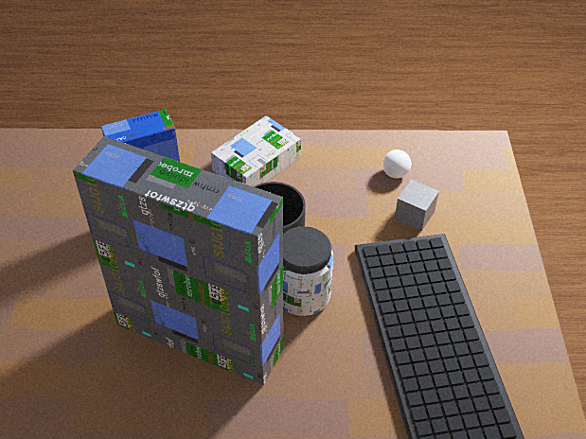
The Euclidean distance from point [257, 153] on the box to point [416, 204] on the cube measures 24.9 centimeters.
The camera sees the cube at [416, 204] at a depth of 109.2 centimeters.
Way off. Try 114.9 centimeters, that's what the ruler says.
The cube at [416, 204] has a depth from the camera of 114.9 centimeters.
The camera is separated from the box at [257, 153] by 122.4 centimeters.
